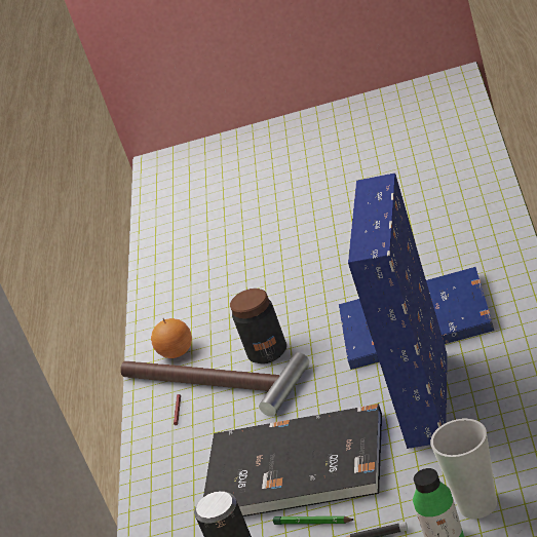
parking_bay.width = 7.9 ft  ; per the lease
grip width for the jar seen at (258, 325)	0.2 ft
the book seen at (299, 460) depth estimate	7 ft
